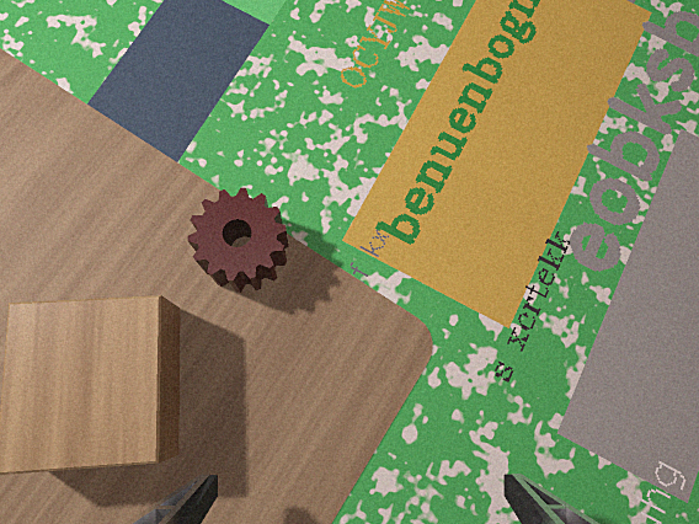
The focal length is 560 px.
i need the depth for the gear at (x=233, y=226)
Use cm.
19.2 cm

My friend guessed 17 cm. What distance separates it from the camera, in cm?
19.2 cm

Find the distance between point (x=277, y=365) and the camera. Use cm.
19.5 cm

